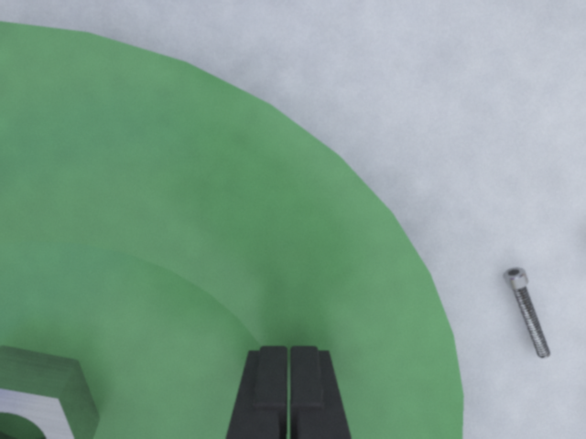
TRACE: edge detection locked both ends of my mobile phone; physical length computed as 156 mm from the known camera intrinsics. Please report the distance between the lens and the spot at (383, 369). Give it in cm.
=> 13.2 cm
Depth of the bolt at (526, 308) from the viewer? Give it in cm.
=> 14.2 cm
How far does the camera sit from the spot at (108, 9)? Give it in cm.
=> 11 cm
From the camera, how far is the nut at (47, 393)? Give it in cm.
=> 10.9 cm
